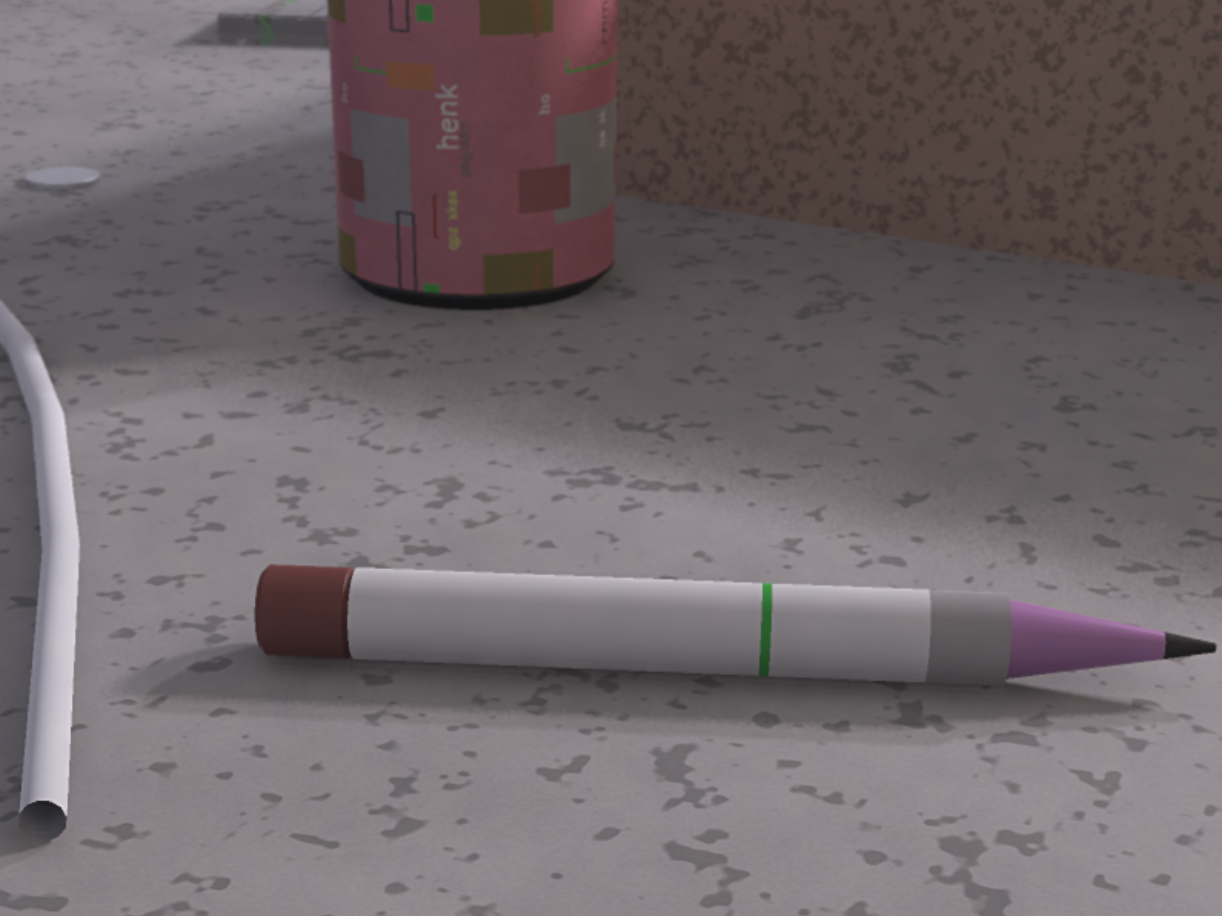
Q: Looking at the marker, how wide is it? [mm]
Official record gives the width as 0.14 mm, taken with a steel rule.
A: 0.14 mm can't be right. It looks like about 13 mm.
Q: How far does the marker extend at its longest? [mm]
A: 141 mm
